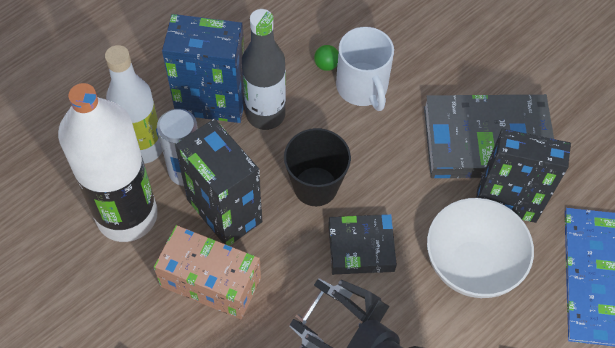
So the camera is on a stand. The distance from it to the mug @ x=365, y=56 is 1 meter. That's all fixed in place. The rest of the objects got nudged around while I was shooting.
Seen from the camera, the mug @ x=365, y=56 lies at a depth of 1 meter.
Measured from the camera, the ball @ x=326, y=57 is 0.984 meters away.
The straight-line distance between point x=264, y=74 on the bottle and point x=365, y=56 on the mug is 0.164 meters.
